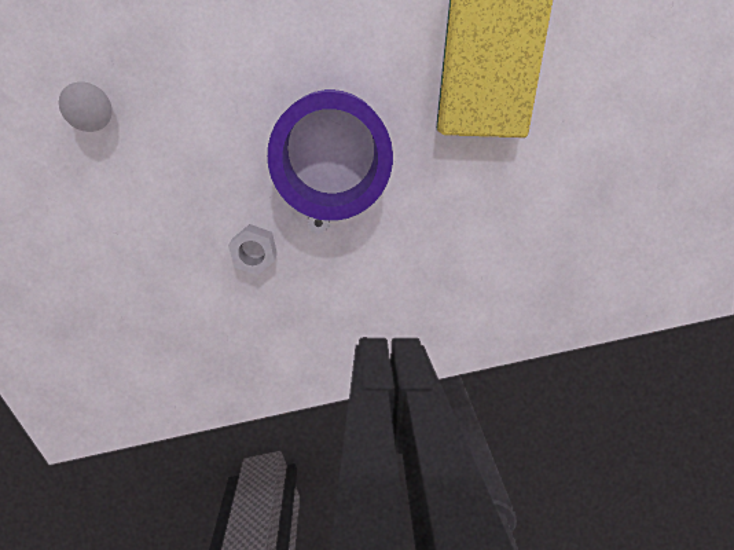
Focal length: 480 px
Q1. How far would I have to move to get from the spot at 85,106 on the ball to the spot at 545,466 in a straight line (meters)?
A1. 1.895 m

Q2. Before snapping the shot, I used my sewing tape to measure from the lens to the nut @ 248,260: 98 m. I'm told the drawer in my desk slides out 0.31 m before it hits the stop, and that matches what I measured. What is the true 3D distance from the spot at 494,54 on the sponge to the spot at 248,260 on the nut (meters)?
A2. 0.272 m

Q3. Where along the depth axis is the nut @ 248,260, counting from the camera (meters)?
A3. That 98 m doesn't fit this picture. I'd estimate 0.448 m.

